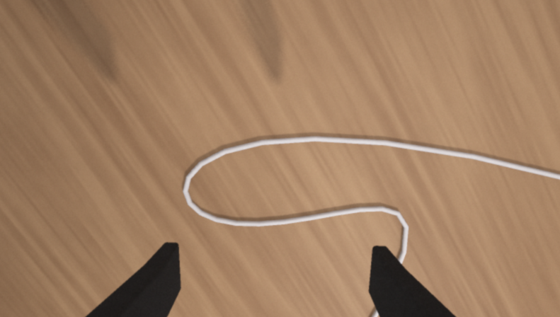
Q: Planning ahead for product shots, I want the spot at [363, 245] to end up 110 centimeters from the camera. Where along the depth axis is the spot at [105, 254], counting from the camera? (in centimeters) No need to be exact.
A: about 22 centimeters
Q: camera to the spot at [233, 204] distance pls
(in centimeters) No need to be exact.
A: about 21 centimeters
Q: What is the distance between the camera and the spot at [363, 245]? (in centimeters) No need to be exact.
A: about 22 centimeters
